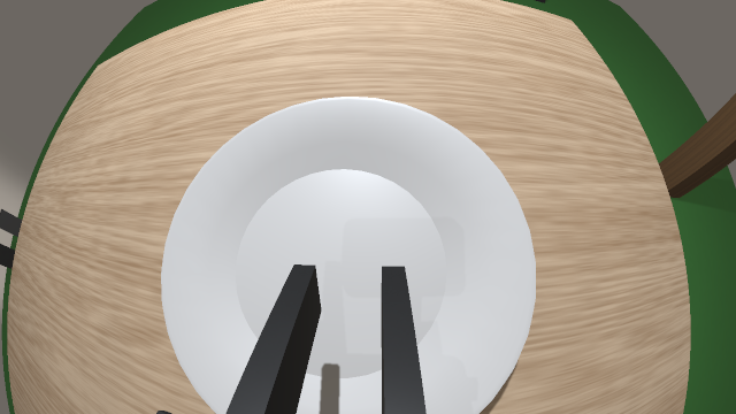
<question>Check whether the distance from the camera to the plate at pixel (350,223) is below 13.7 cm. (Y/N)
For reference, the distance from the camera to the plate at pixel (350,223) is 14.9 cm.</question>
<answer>N</answer>
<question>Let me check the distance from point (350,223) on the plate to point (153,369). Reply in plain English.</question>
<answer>It comes to 17 cm.</answer>
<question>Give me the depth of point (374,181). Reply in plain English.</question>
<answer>15.8 cm from the camera.</answer>
